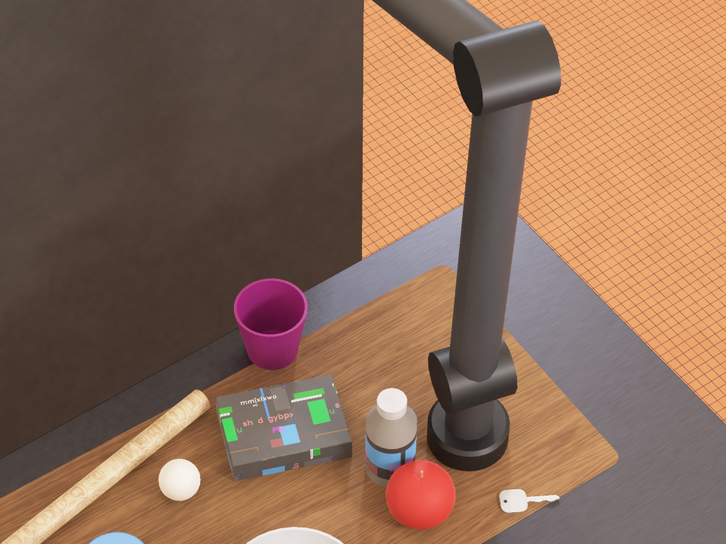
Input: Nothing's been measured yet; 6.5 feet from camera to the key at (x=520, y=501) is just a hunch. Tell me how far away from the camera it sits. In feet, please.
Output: 7.3
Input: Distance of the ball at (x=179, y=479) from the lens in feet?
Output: 7.2
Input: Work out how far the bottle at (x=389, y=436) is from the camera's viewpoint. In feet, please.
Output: 7.2
